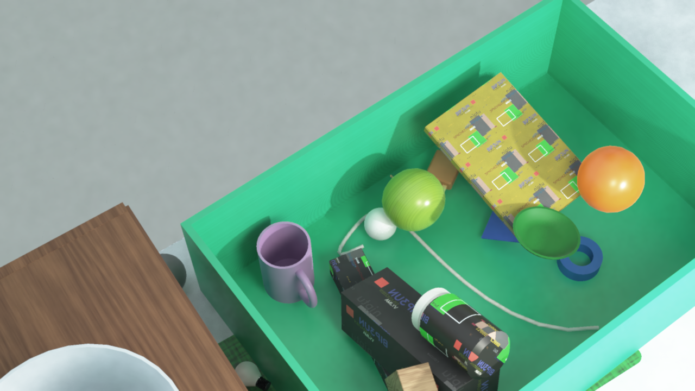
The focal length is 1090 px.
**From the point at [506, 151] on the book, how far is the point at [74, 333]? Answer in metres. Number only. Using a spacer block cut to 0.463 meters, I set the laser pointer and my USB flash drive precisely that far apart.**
0.578

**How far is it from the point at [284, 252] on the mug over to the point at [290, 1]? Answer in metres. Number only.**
1.521

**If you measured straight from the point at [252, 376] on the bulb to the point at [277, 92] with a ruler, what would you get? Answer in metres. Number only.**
1.426

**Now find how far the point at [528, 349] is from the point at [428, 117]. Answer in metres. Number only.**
0.331

